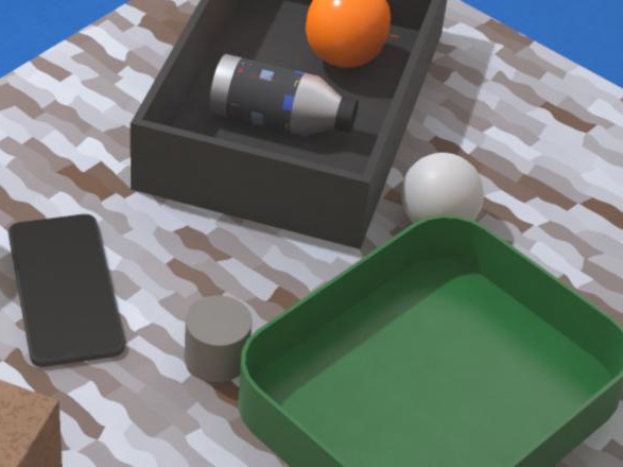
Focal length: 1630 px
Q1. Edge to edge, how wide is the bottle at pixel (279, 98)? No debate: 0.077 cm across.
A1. I think there's been a mix-up: it looks like 5 cm, not 0.077 cm.

